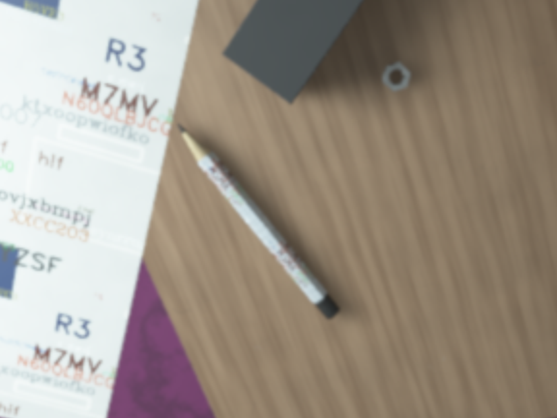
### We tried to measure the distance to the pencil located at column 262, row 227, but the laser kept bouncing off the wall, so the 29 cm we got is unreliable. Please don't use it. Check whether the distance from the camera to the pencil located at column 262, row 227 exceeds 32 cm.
yep

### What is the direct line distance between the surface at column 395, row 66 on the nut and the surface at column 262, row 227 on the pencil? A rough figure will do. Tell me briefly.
Close to 11 cm.

